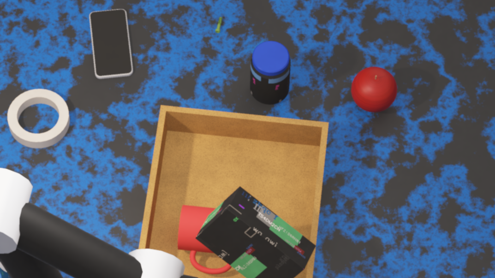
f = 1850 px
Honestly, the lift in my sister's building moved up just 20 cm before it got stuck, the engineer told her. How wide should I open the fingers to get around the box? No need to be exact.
12 cm
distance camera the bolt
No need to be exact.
345 cm
